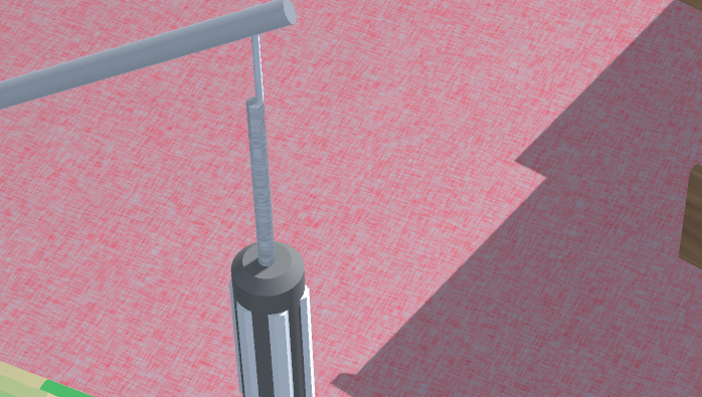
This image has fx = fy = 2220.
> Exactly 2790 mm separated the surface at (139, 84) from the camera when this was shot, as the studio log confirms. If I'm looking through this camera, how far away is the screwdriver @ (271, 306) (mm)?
620
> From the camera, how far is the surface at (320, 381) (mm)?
2468
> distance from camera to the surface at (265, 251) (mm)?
615
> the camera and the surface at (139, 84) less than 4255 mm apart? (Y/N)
Y.
